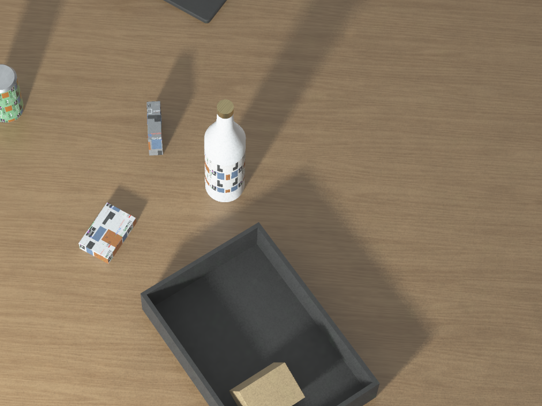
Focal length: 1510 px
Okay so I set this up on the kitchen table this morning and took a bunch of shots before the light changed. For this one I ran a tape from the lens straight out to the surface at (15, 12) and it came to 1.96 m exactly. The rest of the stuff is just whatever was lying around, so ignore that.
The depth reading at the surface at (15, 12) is 1.96 m.
